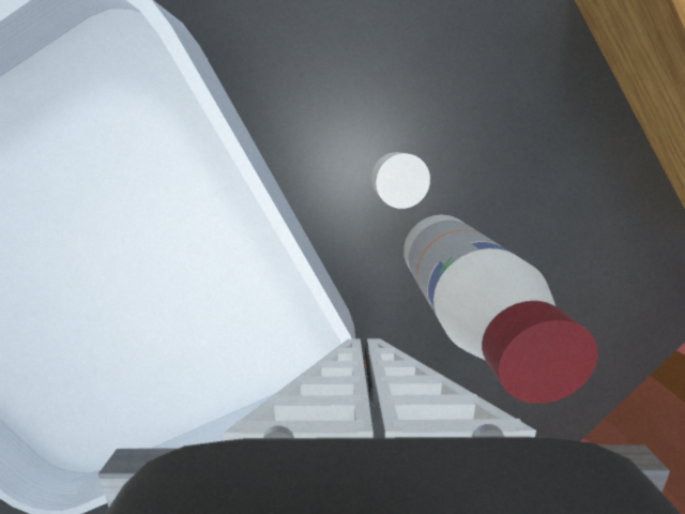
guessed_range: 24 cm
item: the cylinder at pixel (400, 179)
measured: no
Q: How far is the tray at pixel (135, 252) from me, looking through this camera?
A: 20.8 cm.
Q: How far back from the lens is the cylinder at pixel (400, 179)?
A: 17.5 cm.
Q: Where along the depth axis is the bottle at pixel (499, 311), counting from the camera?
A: 11.4 cm.
